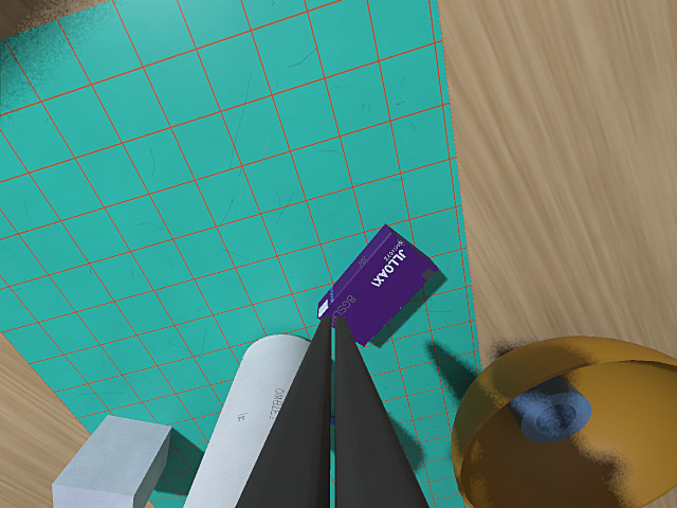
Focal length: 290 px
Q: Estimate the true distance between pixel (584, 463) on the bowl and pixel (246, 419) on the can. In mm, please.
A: 292 millimeters
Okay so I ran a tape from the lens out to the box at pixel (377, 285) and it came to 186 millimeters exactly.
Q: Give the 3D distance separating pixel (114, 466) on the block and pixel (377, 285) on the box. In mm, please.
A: 242 millimeters
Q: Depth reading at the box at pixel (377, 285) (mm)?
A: 186 millimeters
